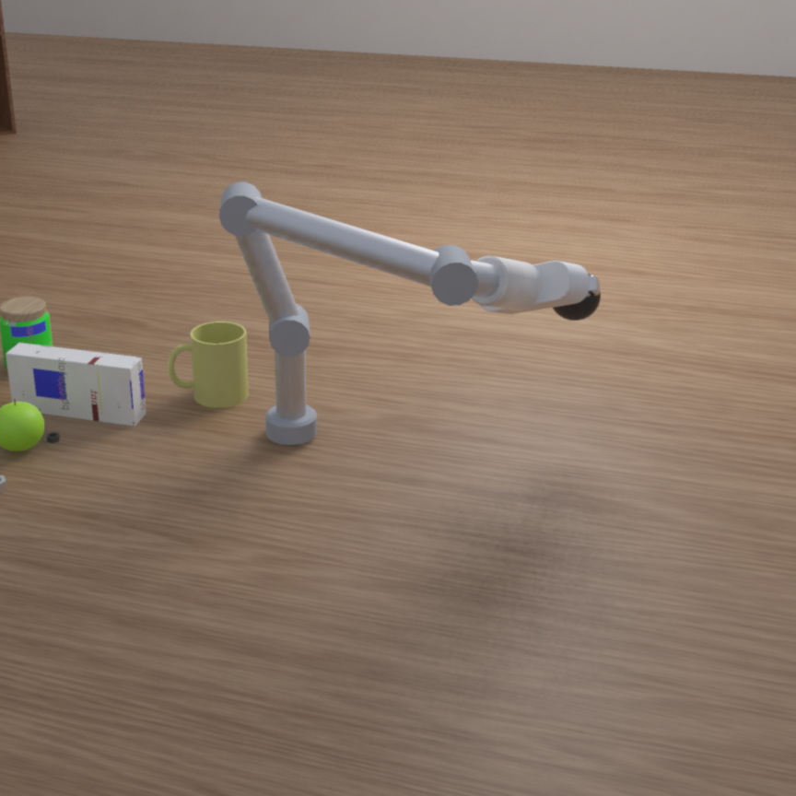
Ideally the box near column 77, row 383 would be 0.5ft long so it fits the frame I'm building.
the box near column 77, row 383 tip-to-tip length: 0.7ft
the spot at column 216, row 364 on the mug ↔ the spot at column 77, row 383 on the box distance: 0.6ft
